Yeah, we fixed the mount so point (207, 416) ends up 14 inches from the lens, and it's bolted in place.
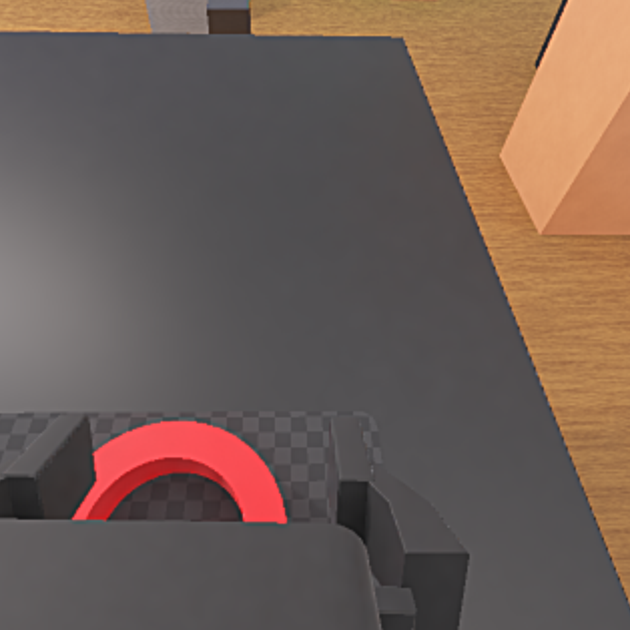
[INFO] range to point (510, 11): 110.6 inches
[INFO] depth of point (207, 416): 14 inches
